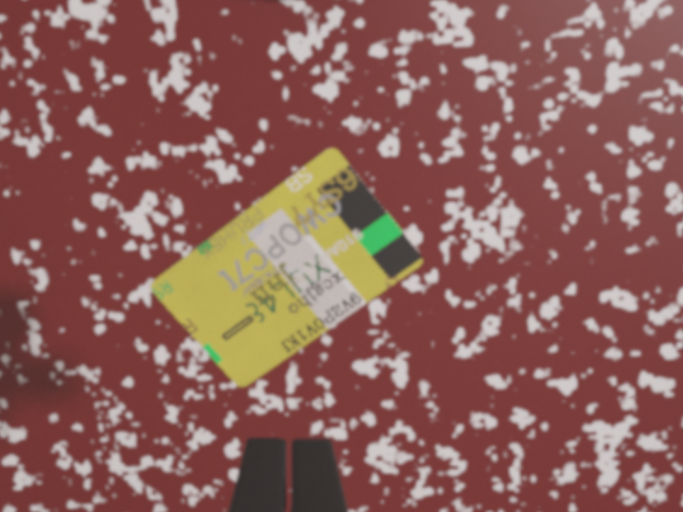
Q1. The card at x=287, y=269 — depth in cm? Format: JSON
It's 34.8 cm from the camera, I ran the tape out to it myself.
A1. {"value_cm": 34.8}

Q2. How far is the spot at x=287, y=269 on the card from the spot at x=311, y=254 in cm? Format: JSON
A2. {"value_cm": 1.3}

